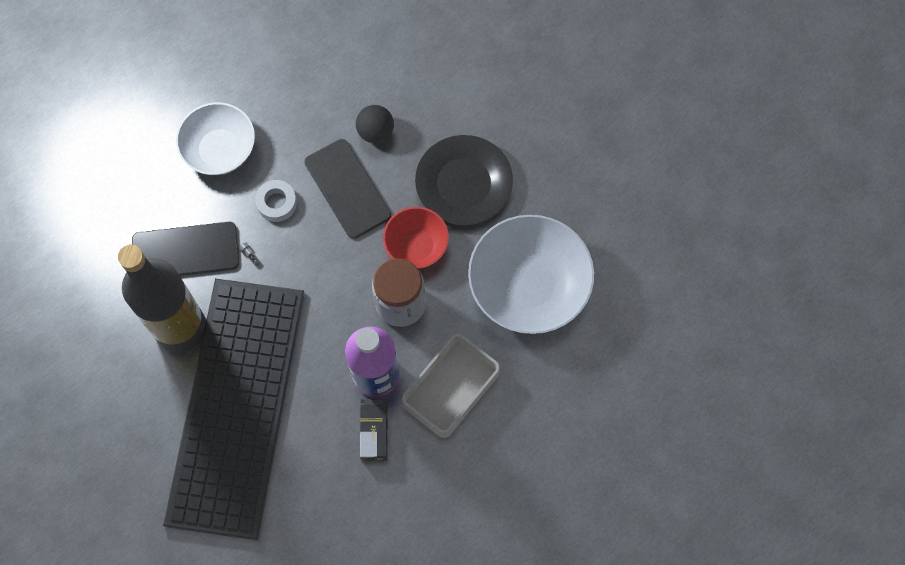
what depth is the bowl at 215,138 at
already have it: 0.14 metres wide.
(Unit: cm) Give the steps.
True size ≈ 14.0 cm, as given
Endpoints: (176, 138), (254, 138)
Apparent size = 254 − 176 = 78 px
Focal length ≈ 1340 px
Depth = focal length × true size / apparent size = 1340 × 14.0 / 78 = 240.5 cm
